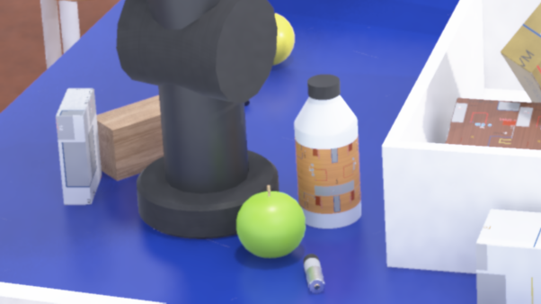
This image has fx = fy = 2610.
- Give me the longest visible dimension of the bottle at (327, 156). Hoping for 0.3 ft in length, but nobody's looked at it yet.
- 0.5 ft
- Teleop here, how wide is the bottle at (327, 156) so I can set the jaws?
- 0.2 ft
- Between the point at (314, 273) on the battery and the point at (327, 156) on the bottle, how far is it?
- 0.4 ft
